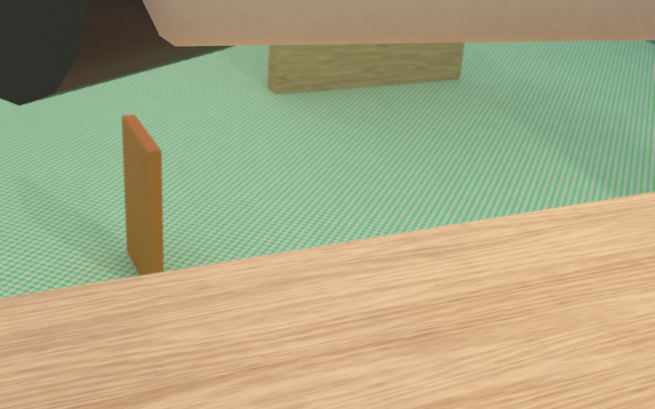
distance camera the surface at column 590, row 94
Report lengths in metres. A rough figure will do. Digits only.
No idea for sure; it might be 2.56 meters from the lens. 3.55
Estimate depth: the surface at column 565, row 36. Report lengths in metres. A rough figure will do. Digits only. 0.22
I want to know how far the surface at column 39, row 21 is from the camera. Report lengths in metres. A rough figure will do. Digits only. 0.25
